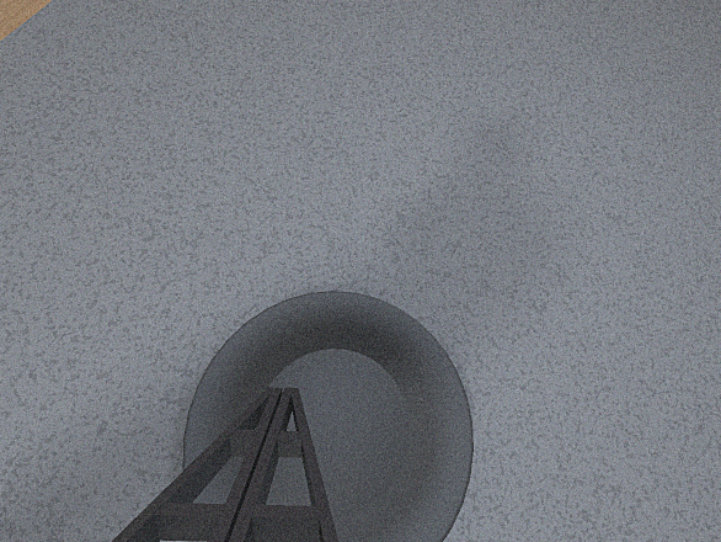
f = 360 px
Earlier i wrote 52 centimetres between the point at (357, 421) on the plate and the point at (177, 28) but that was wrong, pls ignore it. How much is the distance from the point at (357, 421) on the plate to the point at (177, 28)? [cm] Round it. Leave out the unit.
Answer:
48
